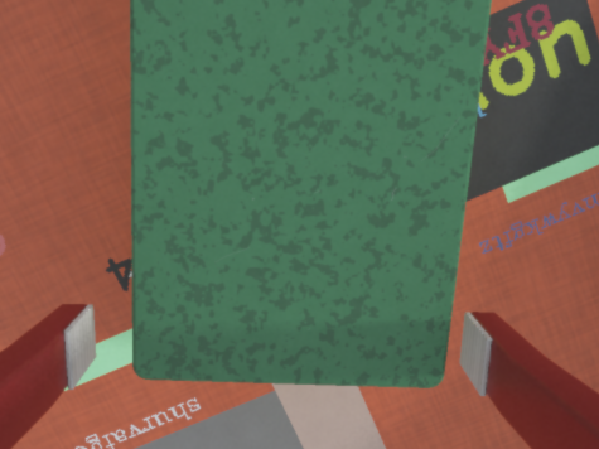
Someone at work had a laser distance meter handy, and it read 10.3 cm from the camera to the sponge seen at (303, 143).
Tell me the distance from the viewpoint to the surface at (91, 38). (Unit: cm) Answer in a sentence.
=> It's 12.5 cm away.
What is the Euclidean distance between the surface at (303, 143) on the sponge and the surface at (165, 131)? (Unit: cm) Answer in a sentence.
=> I get 2.5 cm.
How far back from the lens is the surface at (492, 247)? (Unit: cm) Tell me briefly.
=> Depth: 14.1 cm.
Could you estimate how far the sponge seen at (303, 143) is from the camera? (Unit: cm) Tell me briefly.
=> 10.3 cm, going by the figure you gave.
